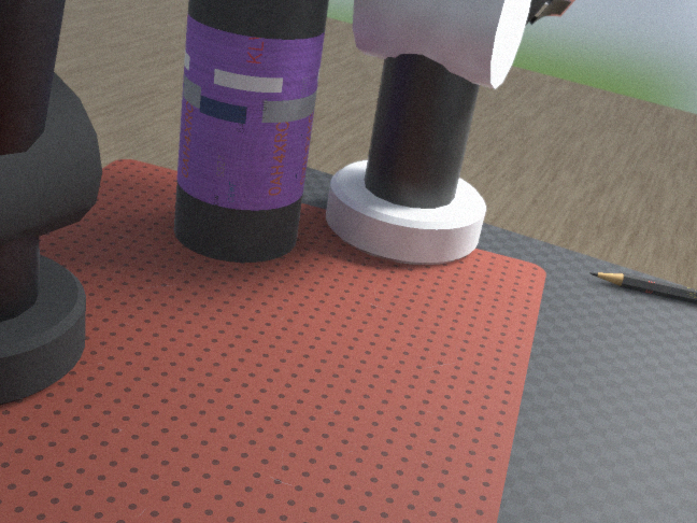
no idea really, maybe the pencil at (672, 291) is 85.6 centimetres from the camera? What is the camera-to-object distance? The z-distance from the camera to the pencil at (672, 291) is 66.4 centimetres.
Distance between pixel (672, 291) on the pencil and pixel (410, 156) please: Pixel (672, 291) on the pencil and pixel (410, 156) are 22 centimetres apart.
